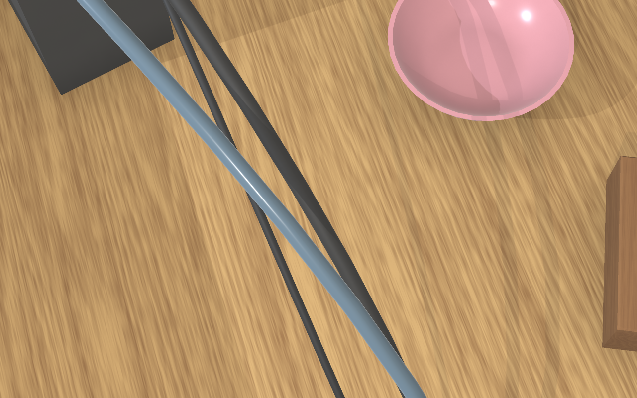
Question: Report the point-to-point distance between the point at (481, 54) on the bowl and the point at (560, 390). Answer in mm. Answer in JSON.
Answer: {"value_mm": 215}

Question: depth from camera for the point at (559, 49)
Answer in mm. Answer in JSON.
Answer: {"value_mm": 663}

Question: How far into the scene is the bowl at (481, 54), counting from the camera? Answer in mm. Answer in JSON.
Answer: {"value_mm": 683}

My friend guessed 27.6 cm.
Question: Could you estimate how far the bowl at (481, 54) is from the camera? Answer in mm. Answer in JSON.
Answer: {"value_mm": 683}

